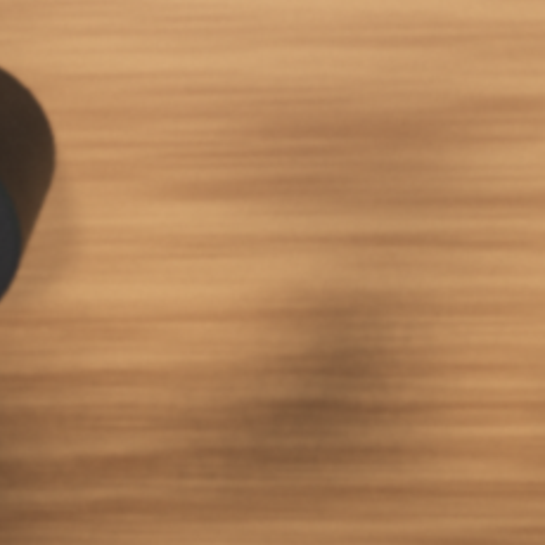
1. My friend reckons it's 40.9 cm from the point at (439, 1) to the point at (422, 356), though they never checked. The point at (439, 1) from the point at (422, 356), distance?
6.6 cm
